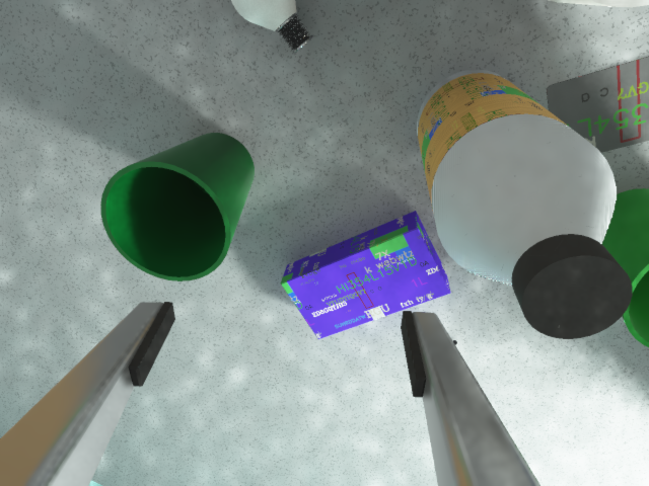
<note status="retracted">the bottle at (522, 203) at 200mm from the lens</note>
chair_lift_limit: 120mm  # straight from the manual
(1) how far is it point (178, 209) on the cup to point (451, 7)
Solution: Just about 222mm.
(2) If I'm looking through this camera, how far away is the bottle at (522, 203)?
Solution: 156mm.
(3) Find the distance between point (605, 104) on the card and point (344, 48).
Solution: Close to 172mm.
